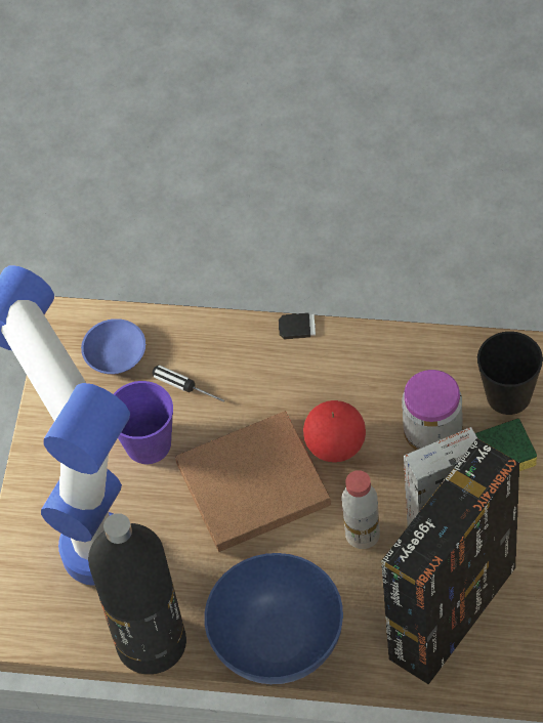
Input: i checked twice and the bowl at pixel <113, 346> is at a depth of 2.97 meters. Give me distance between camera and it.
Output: 2.97 meters
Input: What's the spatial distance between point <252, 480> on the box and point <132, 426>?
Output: about 0.18 meters
